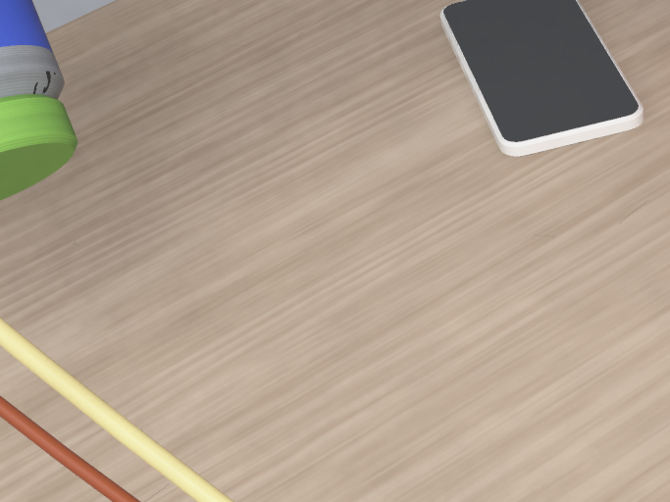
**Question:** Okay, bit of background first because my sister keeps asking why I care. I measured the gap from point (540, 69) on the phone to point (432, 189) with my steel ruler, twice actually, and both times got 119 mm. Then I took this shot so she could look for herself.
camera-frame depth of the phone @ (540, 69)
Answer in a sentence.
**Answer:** The camera is separated from the phone @ (540, 69) by 1166 mm.

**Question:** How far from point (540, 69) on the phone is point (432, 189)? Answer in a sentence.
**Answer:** Point (540, 69) on the phone and point (432, 189) are 119 mm apart.

